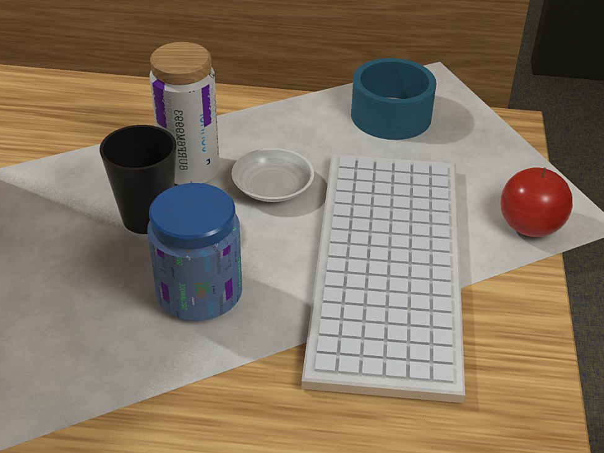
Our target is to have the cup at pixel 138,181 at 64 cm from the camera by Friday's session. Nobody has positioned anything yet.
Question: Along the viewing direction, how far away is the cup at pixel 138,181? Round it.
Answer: roughly 79 cm

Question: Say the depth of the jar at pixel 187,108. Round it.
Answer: roughly 83 cm

